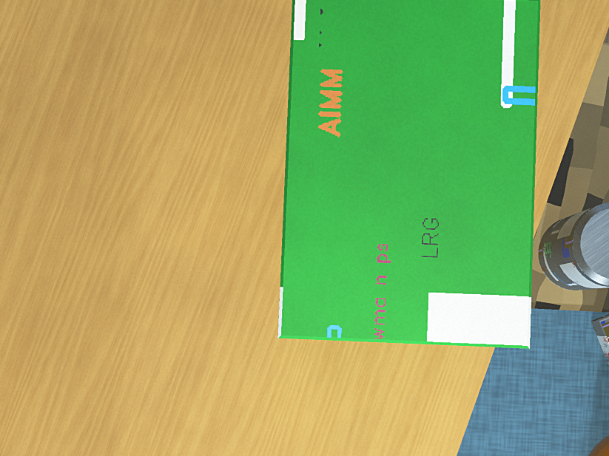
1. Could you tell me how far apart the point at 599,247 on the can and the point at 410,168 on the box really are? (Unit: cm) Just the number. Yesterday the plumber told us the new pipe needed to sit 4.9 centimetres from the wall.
51.3
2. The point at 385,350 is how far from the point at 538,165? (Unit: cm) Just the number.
9.2
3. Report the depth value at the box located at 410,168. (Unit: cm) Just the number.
34.8
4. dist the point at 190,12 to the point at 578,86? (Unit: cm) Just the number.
15.2
